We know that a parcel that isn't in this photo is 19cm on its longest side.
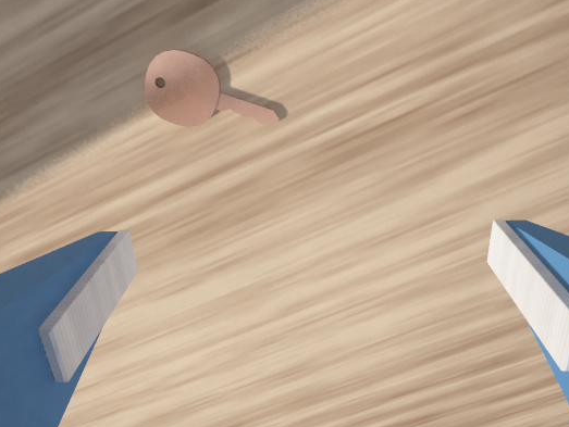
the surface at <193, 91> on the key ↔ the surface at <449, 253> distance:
12.8cm
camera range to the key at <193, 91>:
17.5cm
